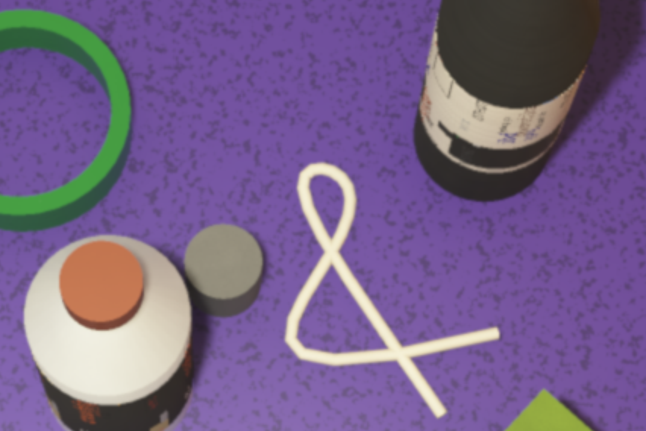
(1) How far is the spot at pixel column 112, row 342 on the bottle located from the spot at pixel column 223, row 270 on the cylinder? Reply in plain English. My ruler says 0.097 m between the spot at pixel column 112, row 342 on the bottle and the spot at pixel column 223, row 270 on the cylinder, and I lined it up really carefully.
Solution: No need to estimate: it's 0.097 m.
